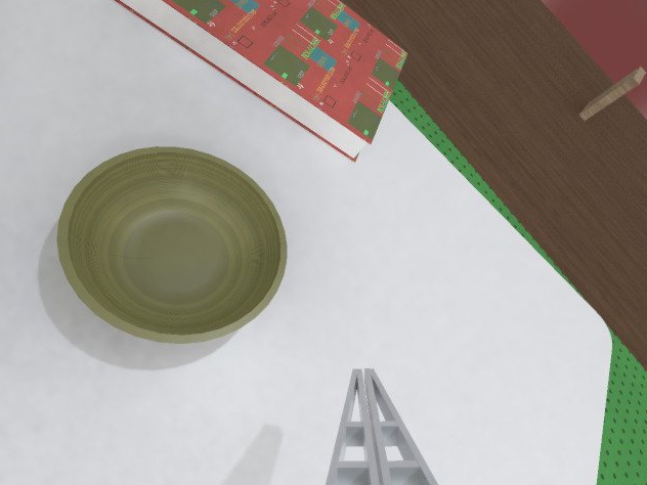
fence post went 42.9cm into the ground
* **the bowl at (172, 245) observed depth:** 16.3cm
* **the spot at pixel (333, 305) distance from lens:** 19.2cm
